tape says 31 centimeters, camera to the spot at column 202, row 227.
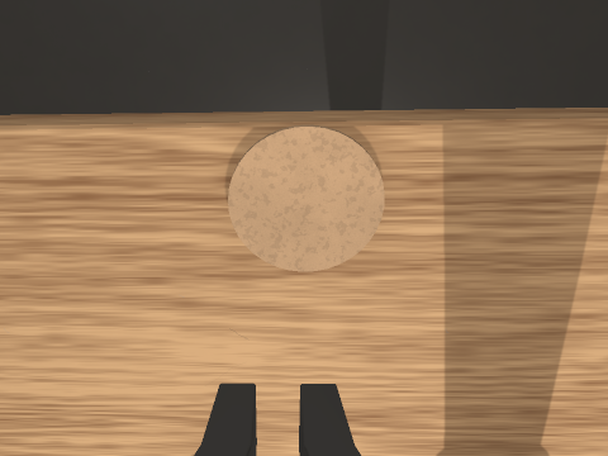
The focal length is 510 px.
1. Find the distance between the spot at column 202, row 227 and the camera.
No need to estimate: it's 31 centimeters.
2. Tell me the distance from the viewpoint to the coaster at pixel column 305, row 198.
That's 30 centimeters.
